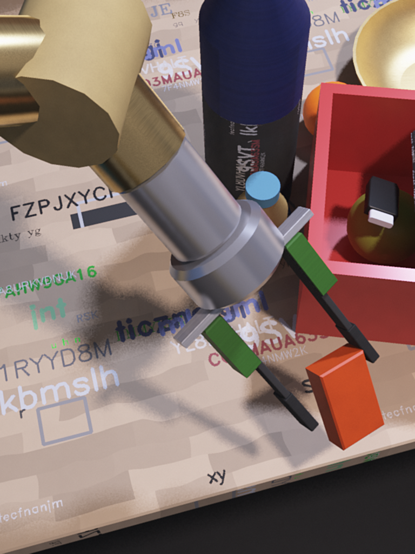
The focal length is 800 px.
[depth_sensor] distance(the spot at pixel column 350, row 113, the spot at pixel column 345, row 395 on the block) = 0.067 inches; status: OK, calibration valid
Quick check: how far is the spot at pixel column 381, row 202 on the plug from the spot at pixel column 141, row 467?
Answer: ~12.3 inches
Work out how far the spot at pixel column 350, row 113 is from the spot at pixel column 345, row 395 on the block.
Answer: 0.067 inches can't be right. It looks like about 11.7 inches.
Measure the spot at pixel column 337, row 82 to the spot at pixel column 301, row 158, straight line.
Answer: ~3.4 inches
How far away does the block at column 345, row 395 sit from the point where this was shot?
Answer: ~23.1 inches
